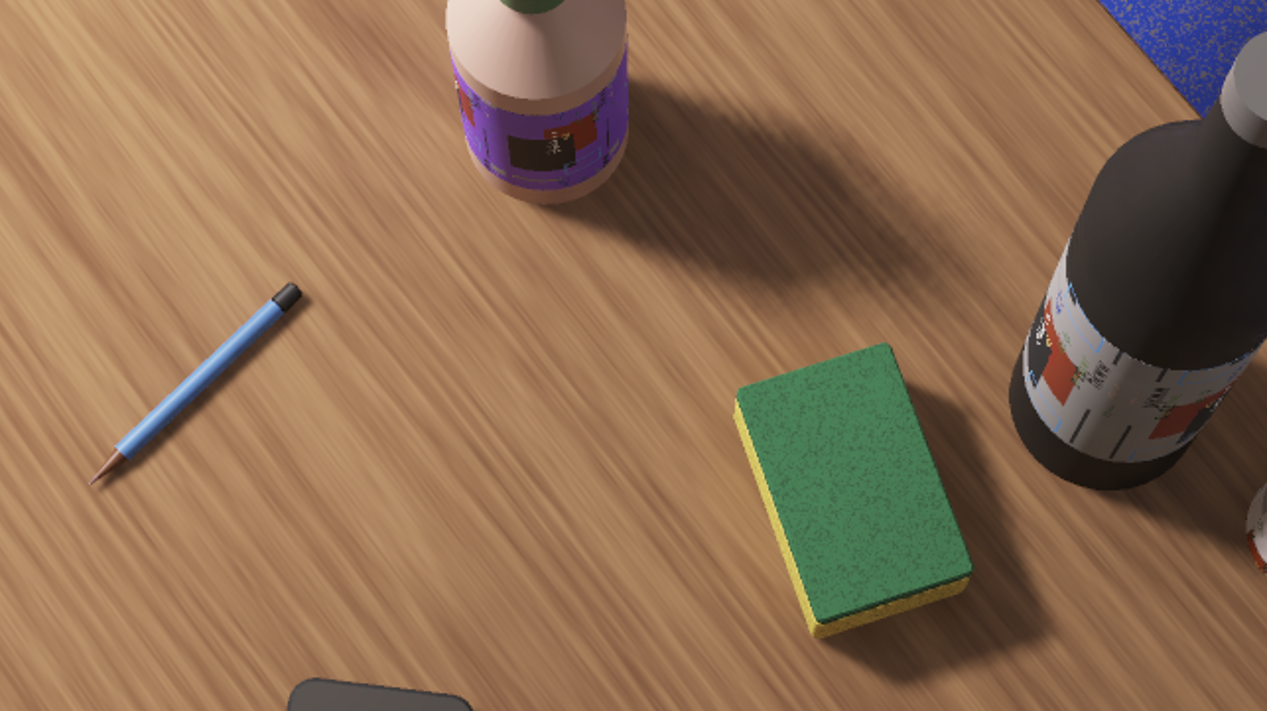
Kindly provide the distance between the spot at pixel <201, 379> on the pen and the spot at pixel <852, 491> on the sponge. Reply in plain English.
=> Estimated: 26.1 cm.
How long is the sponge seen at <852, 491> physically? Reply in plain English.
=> 10 cm.
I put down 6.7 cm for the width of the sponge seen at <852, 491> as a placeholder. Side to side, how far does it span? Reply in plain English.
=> Close to 6.6 cm.
